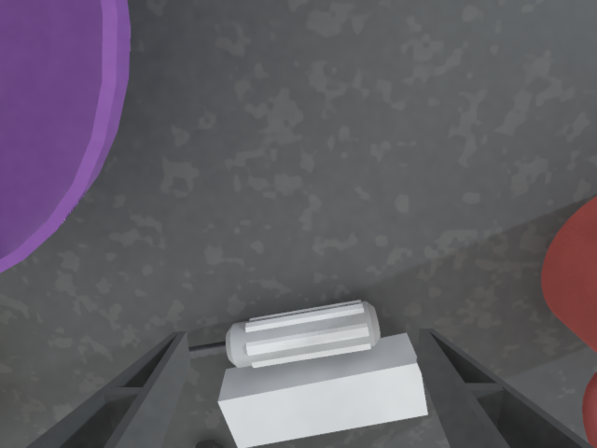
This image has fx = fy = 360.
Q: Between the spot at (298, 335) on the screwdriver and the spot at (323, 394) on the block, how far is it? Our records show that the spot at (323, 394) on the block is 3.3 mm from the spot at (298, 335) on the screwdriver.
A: That 3.3 mm doesn't fit this picture. I'd estimate 3.3 centimetres.
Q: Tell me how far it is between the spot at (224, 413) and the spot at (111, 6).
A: About 15.9 centimetres.
